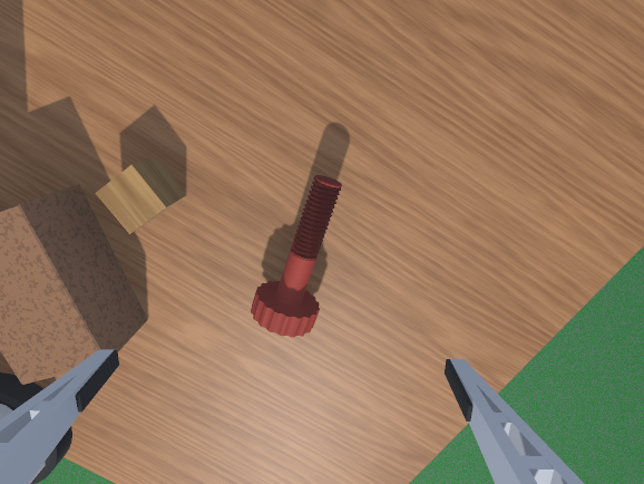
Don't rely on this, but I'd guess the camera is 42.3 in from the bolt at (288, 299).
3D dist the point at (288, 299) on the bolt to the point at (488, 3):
7.2 in
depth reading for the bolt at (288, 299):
8.9 in
